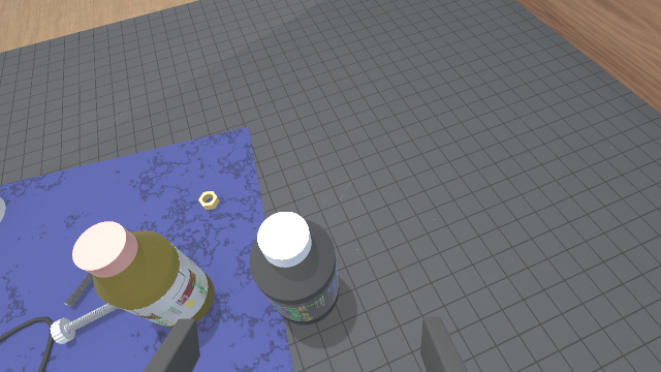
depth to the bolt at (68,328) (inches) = 11
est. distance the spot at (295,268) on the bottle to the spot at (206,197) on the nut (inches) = 7
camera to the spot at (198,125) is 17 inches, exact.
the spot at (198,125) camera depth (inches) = 17
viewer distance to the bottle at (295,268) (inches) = 9
